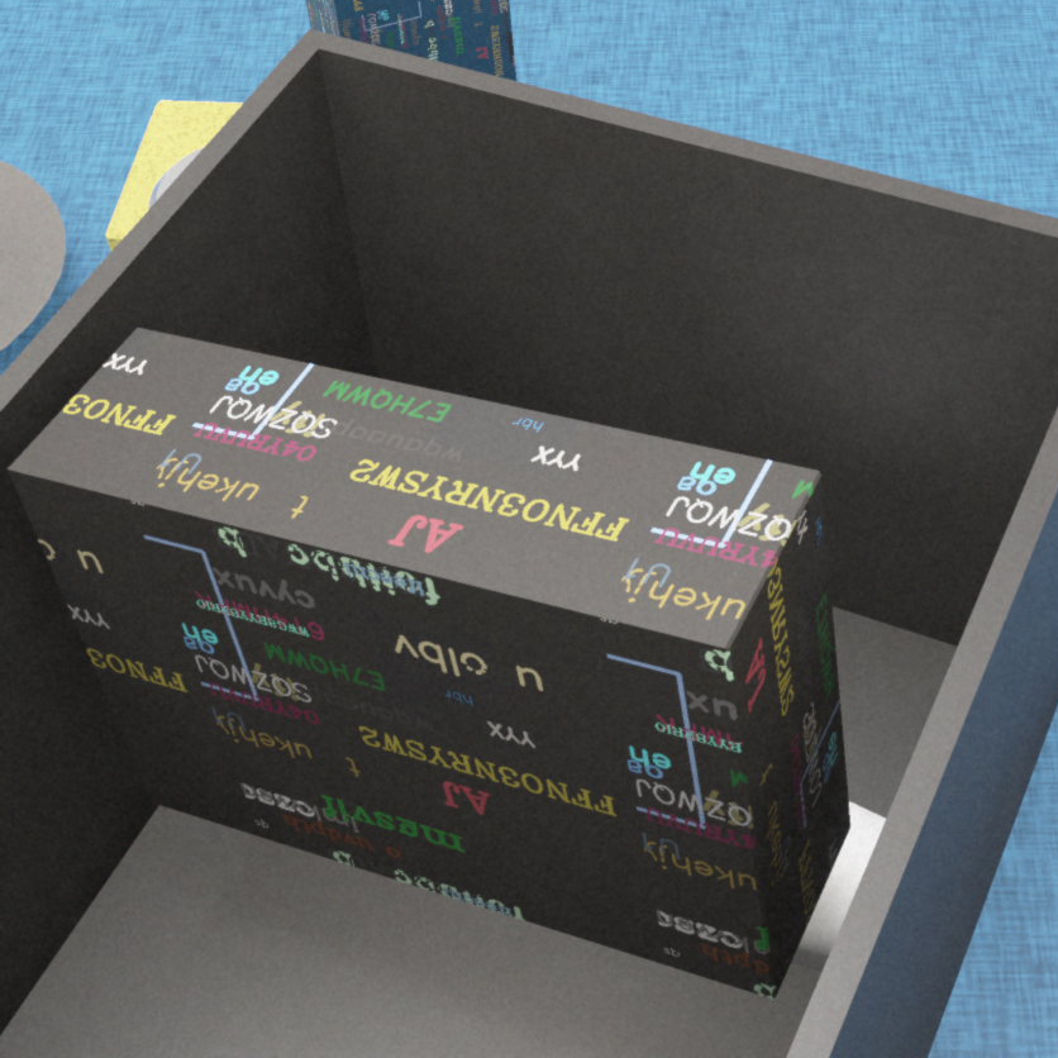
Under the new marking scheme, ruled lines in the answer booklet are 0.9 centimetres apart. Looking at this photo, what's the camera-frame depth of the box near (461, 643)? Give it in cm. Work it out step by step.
Physical size ~ 25.3 cm
Opposite edges: (15, 488), (843, 750)
Apparent size = sqrt((843 - 15)**2 + (750 - 488)**2) = 868 px
Focal length ~ 2080 px
Distance from the camera = focal length * physical size / apparent size = 2080 * 25.3 / 868 = 60.6 cm
